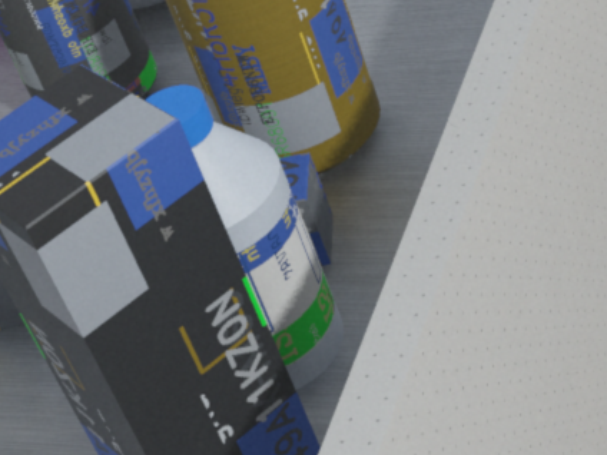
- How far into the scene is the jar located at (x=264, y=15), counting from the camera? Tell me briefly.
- Around 823 mm.
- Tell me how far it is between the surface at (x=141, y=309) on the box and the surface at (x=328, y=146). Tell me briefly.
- That's roughly 265 mm.
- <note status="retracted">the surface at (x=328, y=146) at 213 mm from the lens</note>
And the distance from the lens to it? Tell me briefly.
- Roughly 877 mm from the viewpoint.
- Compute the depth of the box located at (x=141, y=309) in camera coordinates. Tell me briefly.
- It's roughly 632 mm from the lens.
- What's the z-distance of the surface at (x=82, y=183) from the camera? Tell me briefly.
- Estimated at 597 mm.
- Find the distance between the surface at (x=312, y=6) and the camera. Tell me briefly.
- That's 835 mm.
